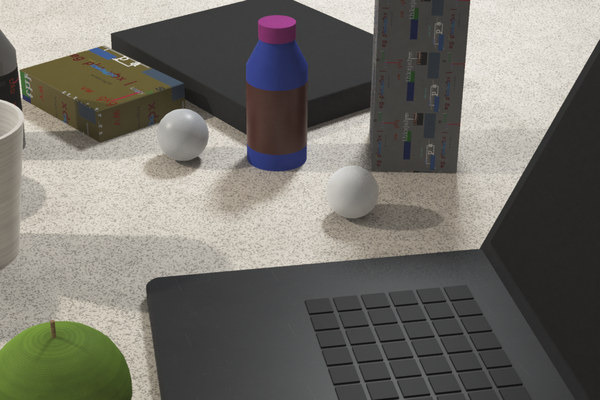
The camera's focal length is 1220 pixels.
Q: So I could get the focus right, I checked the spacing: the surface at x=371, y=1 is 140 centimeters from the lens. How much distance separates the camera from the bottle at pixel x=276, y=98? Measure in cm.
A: Around 98.7 centimeters.
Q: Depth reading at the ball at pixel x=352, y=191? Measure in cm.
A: Around 92.4 centimeters.
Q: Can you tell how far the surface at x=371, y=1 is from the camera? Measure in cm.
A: 140 centimeters.
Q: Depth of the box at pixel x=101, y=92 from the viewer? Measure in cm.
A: Around 108.4 centimeters.
